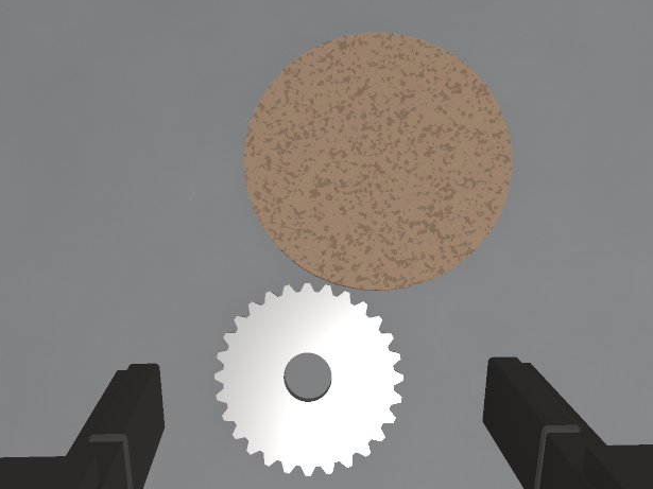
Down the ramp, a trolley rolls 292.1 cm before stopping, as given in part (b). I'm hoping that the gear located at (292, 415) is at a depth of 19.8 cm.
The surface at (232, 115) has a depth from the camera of 18.4 cm.
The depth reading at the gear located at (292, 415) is 16.4 cm.
